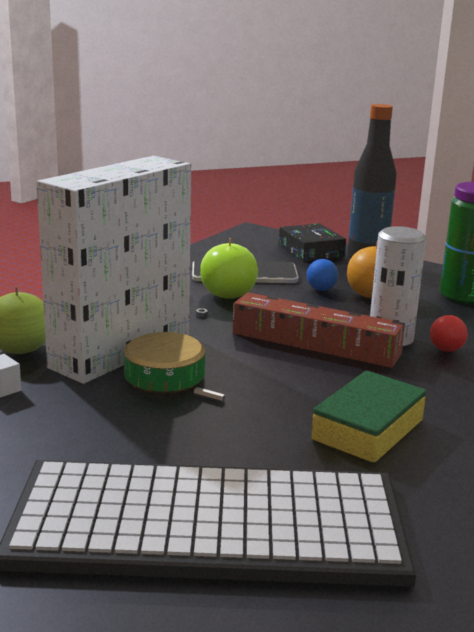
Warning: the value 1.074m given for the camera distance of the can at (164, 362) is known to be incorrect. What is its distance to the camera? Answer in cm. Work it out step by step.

True span ≈ 8.2 cm
Opposite edges: (124, 362), (204, 362)
Span in pixels = 204 - 124 = 80 px
Focal length ≈ 850 px
Depth = focal length · true span / span in pixels = 850 · 8.2 / 80 = 87.1 cm
